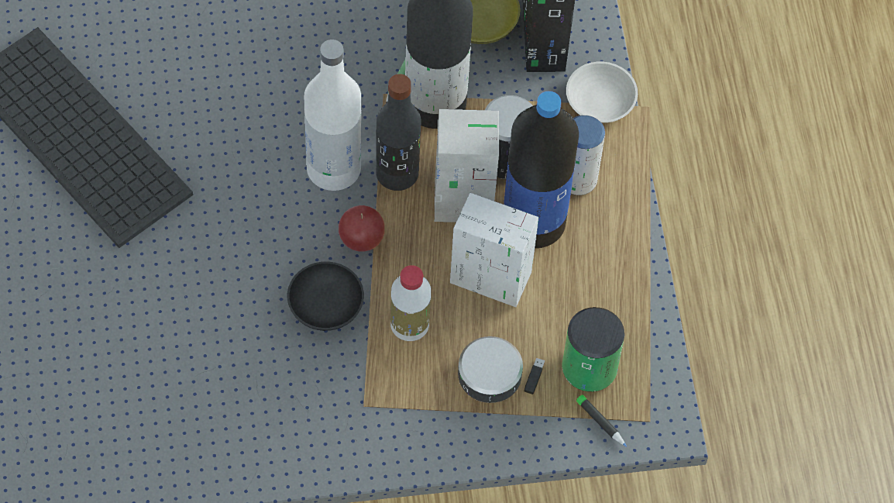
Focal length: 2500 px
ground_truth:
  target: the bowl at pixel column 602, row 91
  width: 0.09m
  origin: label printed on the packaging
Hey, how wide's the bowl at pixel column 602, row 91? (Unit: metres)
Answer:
0.09m
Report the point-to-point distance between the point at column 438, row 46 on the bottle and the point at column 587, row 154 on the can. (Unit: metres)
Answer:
0.23m
